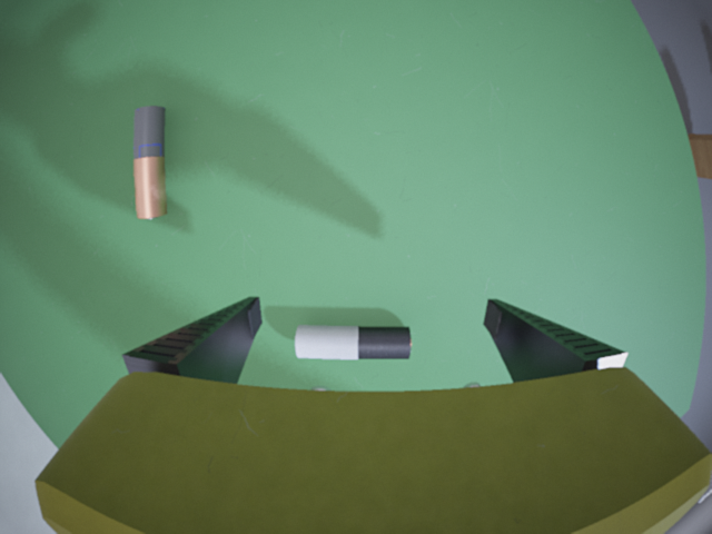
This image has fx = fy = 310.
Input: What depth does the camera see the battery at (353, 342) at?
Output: Roughly 183 mm
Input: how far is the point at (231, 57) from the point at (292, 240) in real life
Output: Roughly 123 mm
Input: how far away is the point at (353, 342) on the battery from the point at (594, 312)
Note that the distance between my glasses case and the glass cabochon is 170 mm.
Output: Roughly 188 mm
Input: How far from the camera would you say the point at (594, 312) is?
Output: Roughly 194 mm
